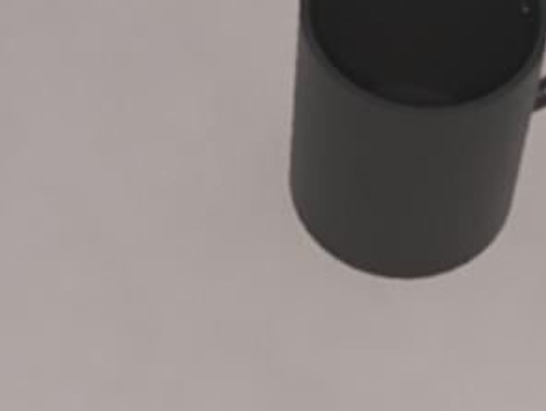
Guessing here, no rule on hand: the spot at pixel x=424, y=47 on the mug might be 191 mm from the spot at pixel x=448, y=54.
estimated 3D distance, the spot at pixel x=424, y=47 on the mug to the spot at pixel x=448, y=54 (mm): 9
